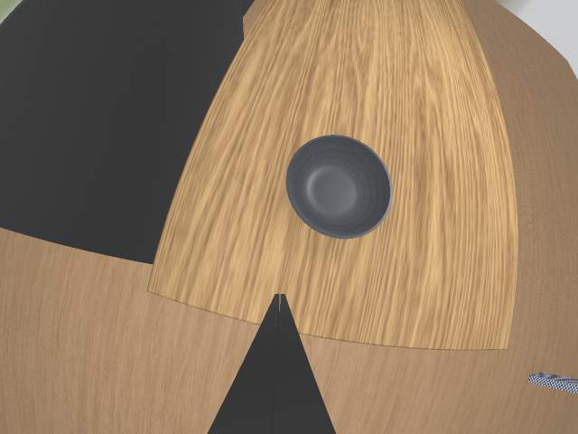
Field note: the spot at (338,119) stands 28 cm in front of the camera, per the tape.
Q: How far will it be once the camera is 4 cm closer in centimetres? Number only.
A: 24
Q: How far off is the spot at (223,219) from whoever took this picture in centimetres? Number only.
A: 24.3
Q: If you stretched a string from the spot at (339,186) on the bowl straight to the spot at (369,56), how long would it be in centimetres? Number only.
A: 21.4
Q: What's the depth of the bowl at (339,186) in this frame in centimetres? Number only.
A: 25.7
